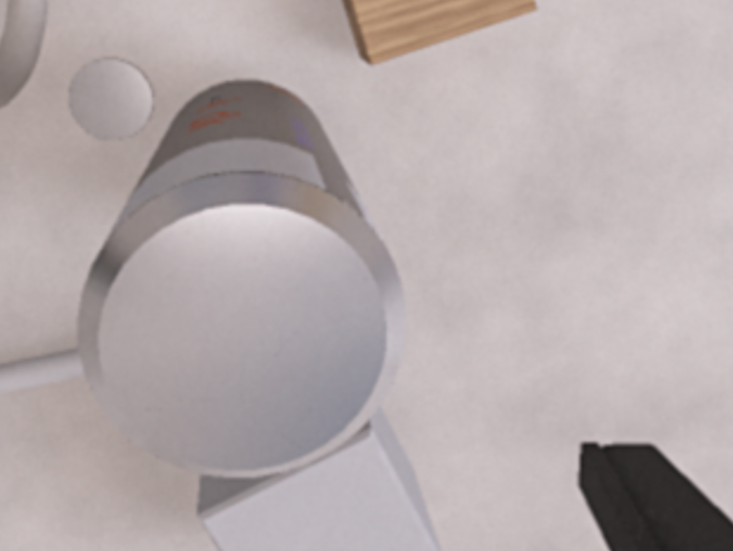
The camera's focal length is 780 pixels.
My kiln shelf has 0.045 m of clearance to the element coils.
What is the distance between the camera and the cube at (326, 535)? 0.236 m
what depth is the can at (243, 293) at 0.122 m
